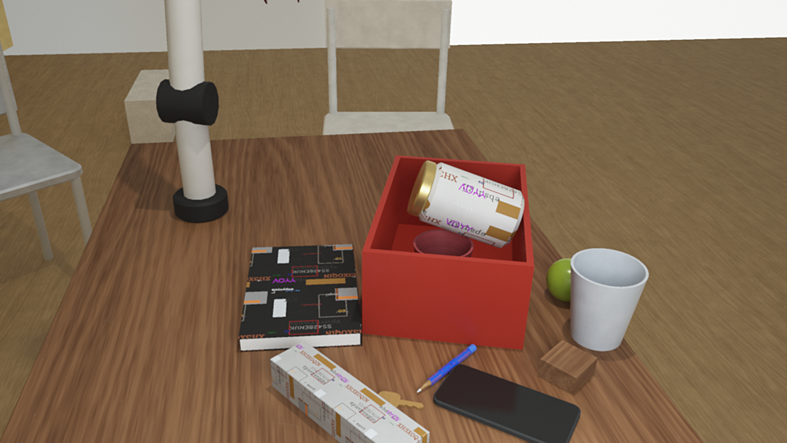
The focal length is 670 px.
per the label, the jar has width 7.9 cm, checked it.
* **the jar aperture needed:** 7.9 cm
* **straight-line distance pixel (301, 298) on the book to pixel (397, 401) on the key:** 21.1 cm
